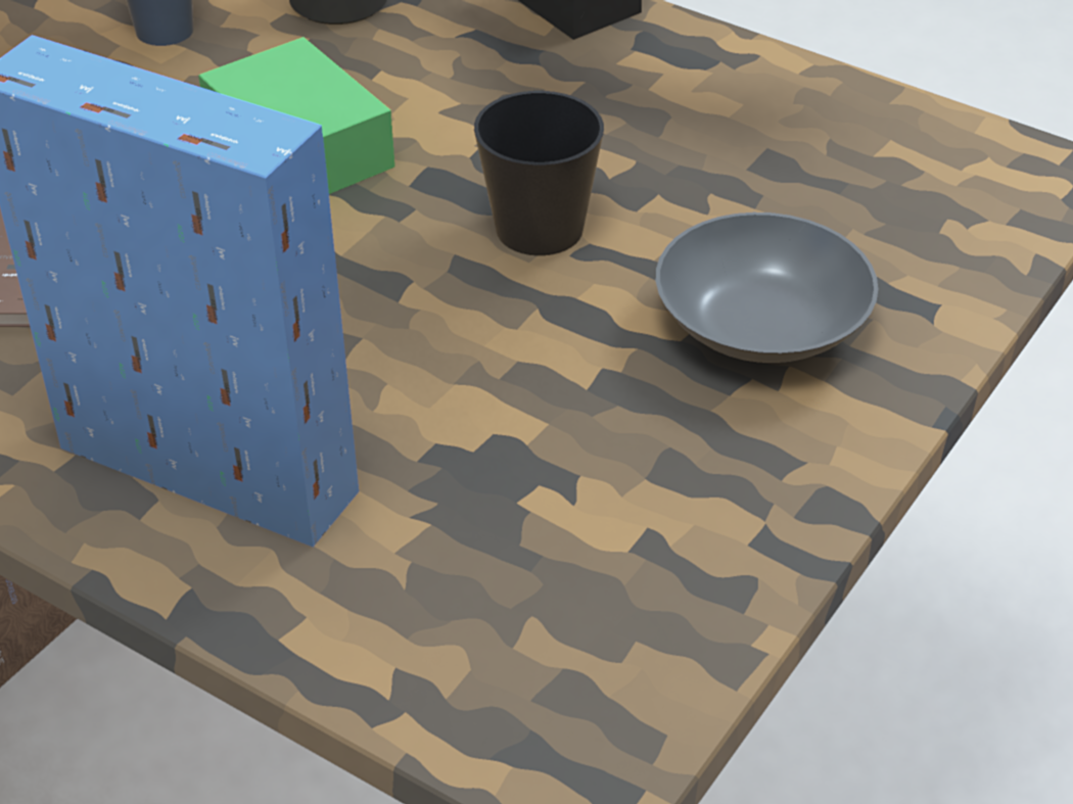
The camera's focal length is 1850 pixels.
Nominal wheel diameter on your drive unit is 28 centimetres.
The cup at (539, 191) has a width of 7.6 centimetres.
